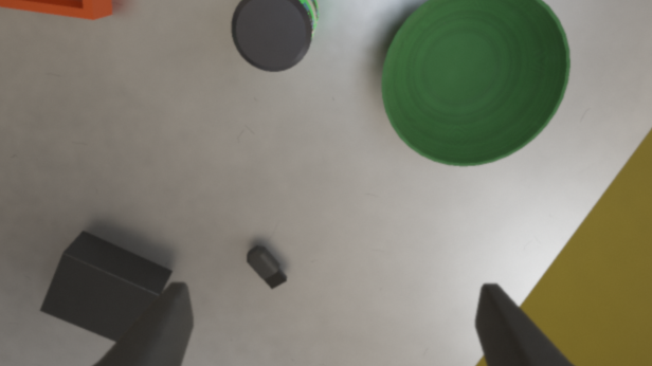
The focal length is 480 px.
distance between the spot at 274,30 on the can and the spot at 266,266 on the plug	11 inches
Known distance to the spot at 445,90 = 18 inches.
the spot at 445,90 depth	18 inches
